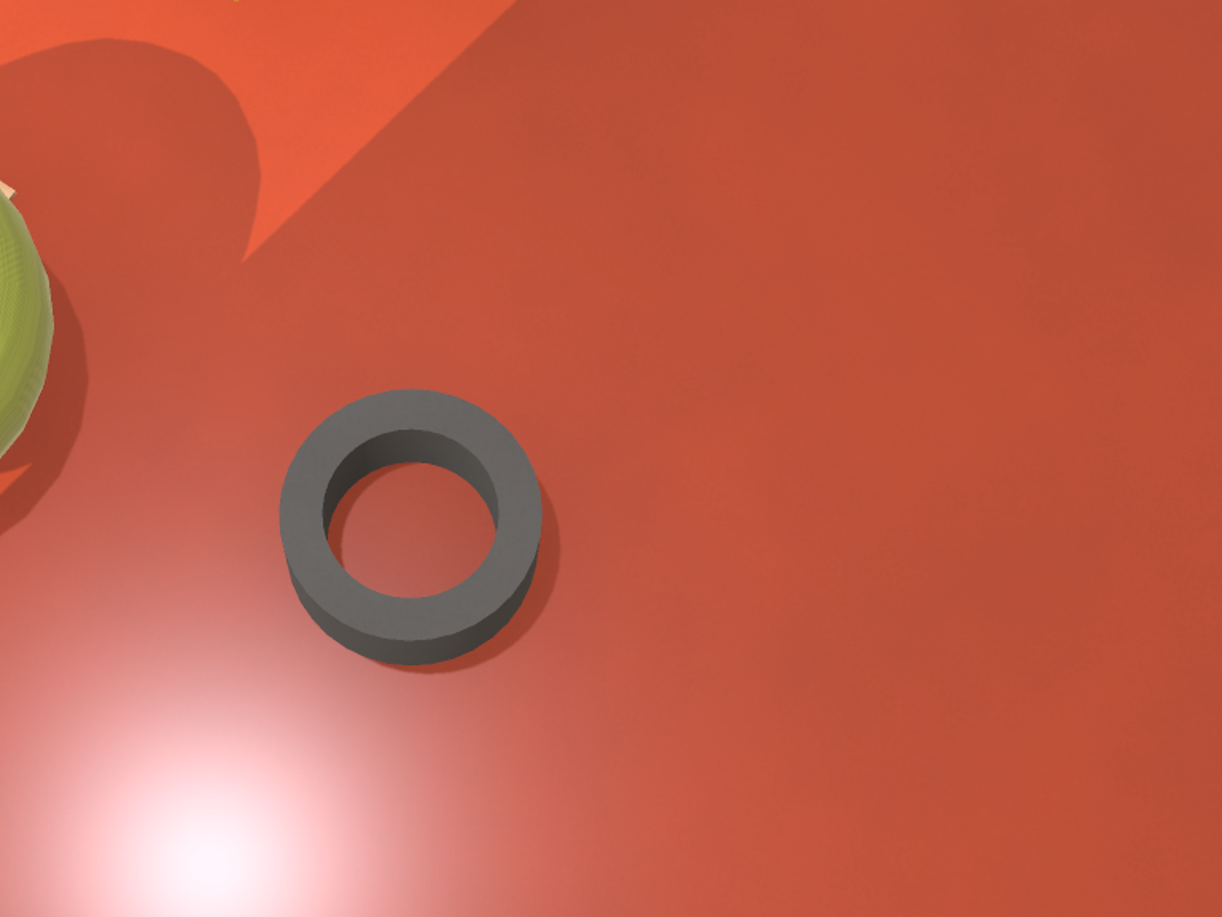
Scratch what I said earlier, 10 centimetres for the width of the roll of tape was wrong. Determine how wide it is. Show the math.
Distance ≈ 42.9 cm
Opposite edges: (280, 526), (540, 526)
Span in pixels = 540 - 280 = 260 px
Focal length ≈ 2380 px
True span = distance * span in pixels / focal length = 42.9 * 260 / 2380 = 4.7 cm
